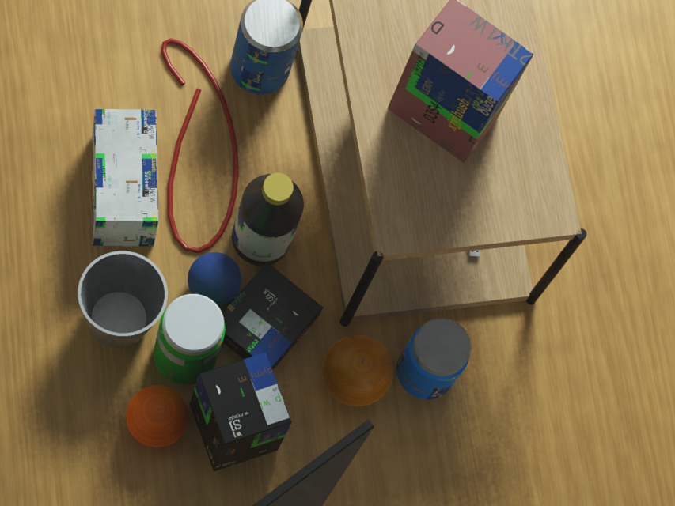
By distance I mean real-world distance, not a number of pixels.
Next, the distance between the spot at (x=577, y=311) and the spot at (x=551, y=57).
approx. 0.3 meters
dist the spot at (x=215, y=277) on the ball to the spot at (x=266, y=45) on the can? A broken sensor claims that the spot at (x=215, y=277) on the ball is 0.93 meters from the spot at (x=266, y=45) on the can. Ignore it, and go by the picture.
approx. 0.25 meters
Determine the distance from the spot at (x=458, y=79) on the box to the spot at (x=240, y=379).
approx. 0.38 meters
